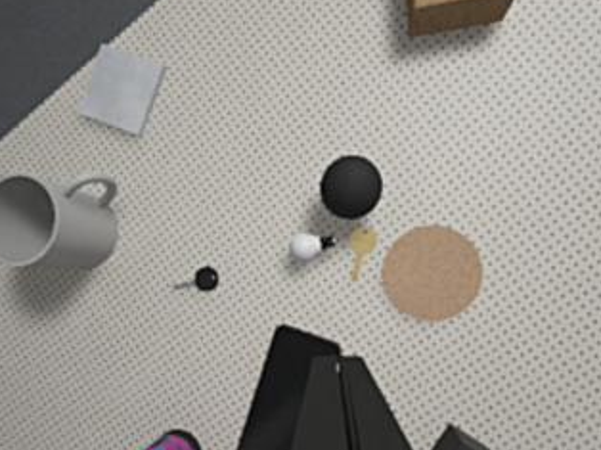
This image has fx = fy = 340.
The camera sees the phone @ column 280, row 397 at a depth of 310 mm.
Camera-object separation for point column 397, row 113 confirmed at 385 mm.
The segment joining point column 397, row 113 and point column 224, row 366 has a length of 337 mm.
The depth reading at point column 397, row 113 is 385 mm.
